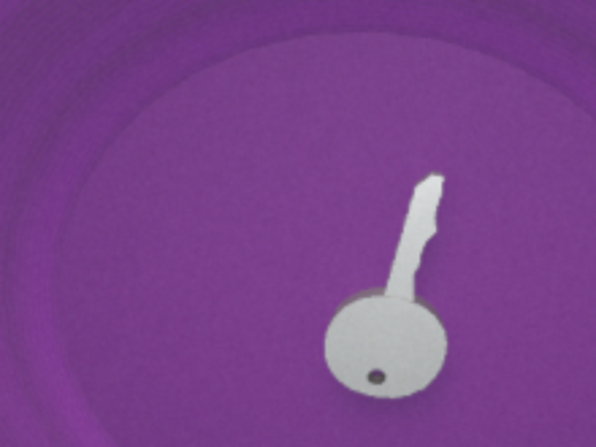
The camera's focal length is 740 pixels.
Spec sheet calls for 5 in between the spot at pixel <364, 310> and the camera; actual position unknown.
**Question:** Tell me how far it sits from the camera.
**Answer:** 5.7 in

